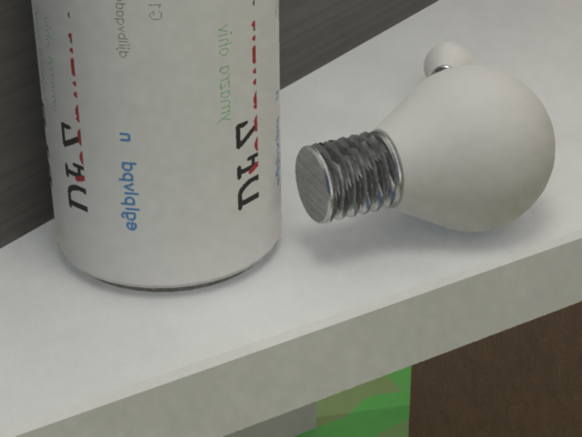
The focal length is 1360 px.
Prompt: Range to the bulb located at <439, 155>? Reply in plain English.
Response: The bulb located at <439, 155> has a depth from the camera of 0.422 m.

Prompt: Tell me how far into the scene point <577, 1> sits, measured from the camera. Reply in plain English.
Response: The camera sees point <577, 1> at a depth of 0.643 m.

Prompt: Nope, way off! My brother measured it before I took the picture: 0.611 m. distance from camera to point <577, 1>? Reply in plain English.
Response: Seen from the camera, point <577, 1> lies at a depth of 0.611 m.

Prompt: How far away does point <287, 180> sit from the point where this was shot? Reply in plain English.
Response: The camera is separated from point <287, 180> by 0.464 m.

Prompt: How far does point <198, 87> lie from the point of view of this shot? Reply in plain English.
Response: The z-distance from the camera to point <198, 87> is 0.369 m.

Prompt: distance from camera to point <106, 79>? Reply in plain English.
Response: Measured from the camera, point <106, 79> is 0.367 m away.

